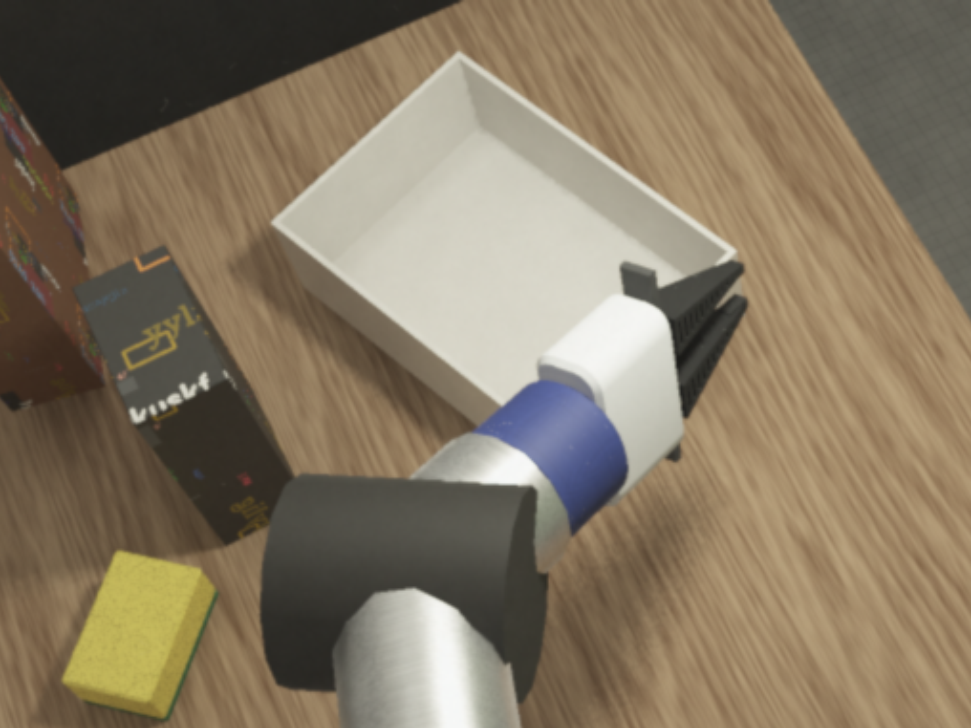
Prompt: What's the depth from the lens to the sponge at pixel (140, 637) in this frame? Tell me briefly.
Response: I'd say 1216 millimeters.

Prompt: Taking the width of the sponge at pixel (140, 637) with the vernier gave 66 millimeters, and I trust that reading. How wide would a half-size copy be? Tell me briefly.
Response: That would be 33 millimeters.

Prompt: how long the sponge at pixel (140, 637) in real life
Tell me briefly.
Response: 94 millimeters end to end.

